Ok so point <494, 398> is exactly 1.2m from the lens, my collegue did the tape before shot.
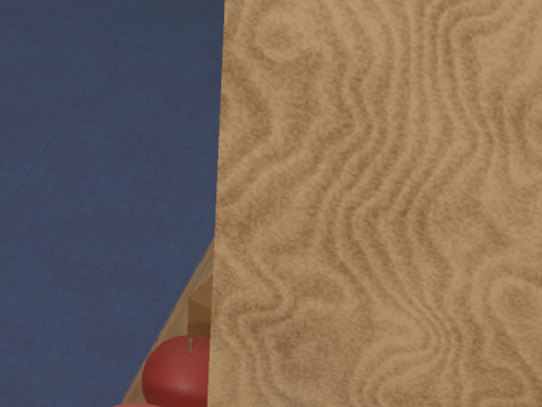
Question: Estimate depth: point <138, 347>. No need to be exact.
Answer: 2.57m

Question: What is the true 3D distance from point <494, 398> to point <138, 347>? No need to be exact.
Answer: 1.39m

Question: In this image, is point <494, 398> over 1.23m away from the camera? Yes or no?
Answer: No

